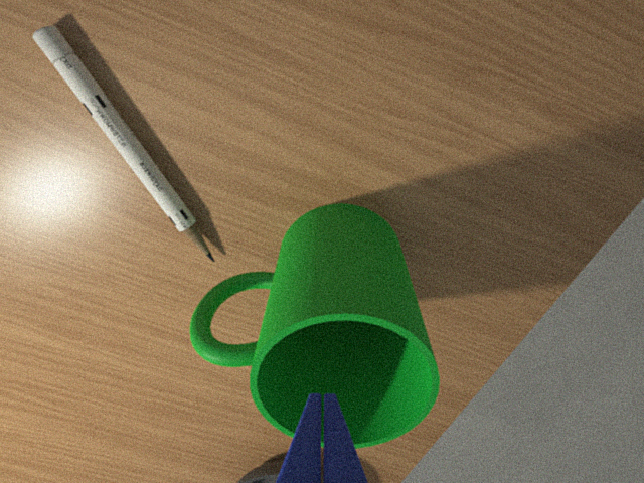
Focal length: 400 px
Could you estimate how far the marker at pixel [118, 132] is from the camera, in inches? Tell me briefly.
That's 8 inches.
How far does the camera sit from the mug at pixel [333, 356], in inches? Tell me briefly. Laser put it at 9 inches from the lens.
9 inches from the camera.
